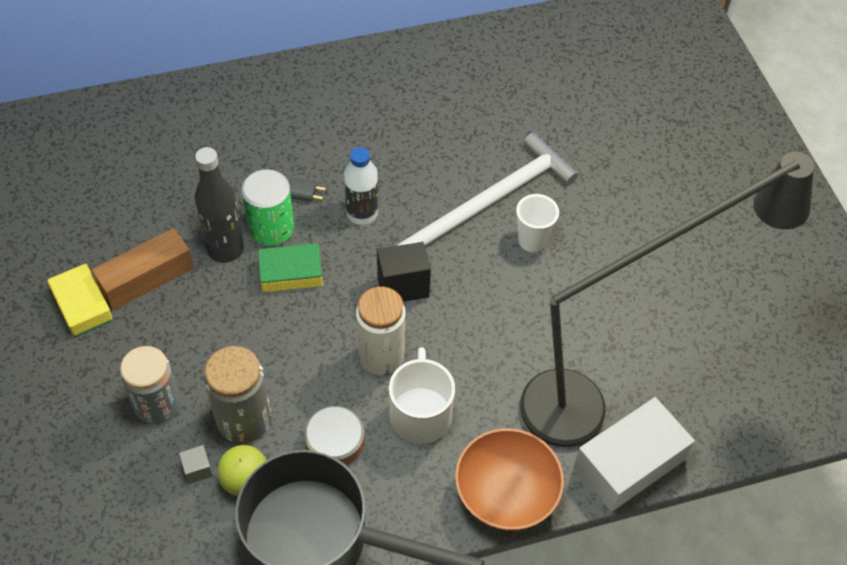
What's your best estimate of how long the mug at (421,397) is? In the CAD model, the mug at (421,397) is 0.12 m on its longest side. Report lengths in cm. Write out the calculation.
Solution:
Physical size = 12.0 cm (your figure)
Answer: 12.0 cm
